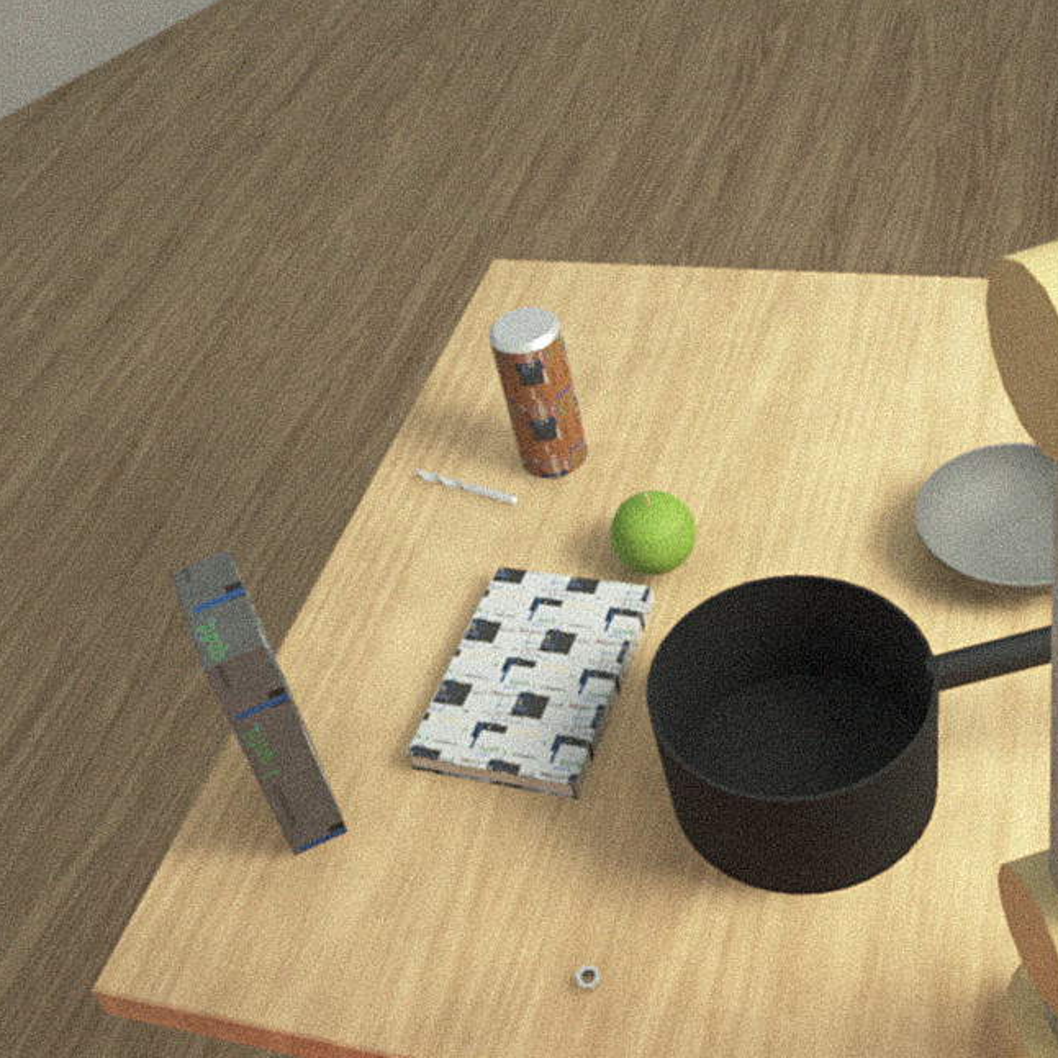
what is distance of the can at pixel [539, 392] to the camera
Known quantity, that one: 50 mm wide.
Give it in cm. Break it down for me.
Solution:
True size = 5.0 cm (from the question)
Endpoints: (506, 401), (571, 385)
Apparent size = √((571 − 506)² + (401 − 385)²) = 67 px
Focal length ≈ 1630 px
Distance = focal length × true size / apparent size = 1630 × 5.0 / 67 = 121.6 cm
